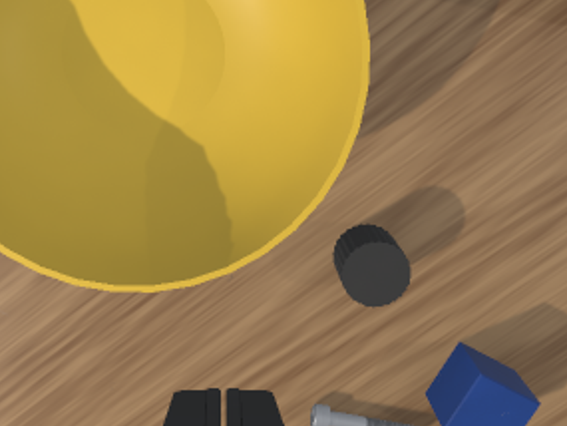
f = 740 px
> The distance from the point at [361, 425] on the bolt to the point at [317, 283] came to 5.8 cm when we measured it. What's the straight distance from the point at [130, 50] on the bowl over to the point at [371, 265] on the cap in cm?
It comes to 11.3 cm.
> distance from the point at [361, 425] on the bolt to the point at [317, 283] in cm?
I get 5.8 cm.
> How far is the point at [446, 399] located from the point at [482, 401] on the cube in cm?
Straight line: 1.4 cm.
